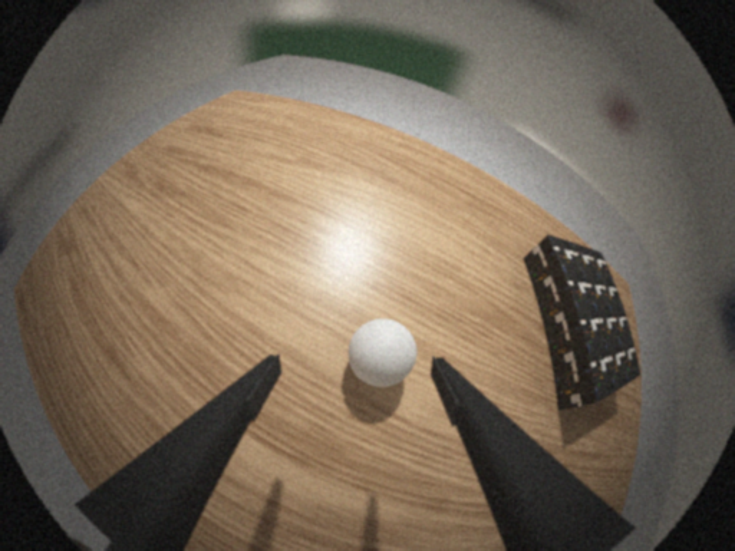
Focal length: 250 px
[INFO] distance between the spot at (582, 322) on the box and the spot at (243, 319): 37.6 cm.
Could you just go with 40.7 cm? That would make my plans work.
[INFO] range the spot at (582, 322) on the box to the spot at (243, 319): 37.6 cm.
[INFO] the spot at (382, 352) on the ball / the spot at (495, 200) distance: 37.4 cm.
